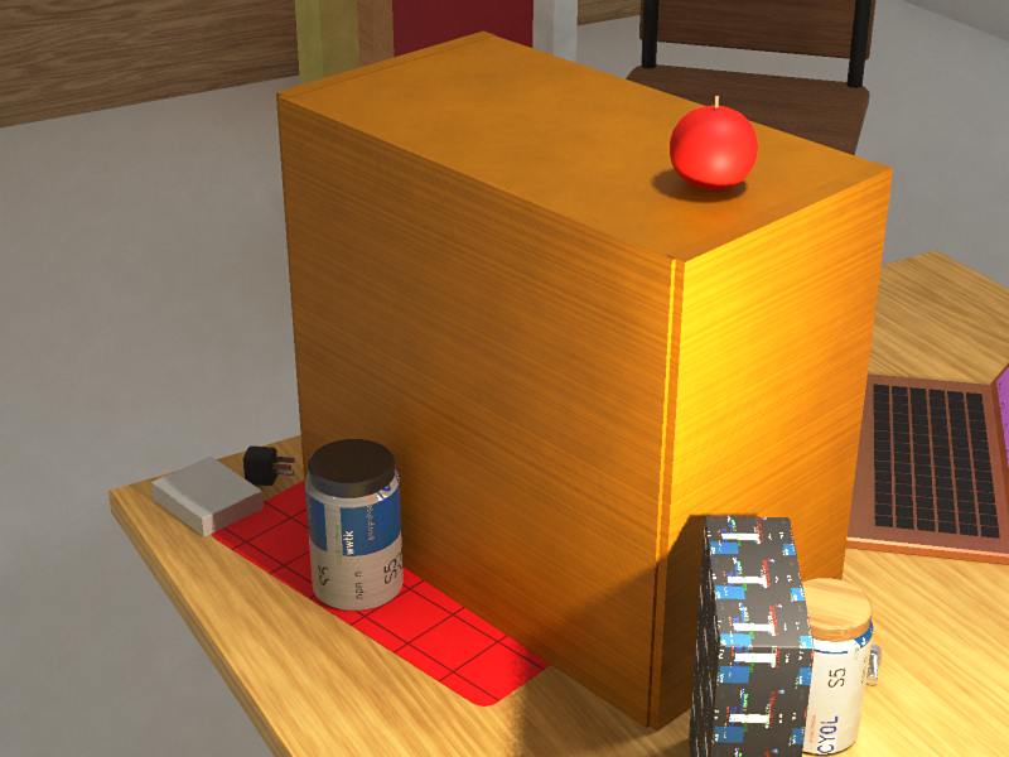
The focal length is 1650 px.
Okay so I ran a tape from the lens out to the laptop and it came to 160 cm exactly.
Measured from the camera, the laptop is 160 cm away.
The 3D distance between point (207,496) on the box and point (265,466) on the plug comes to 7 cm.
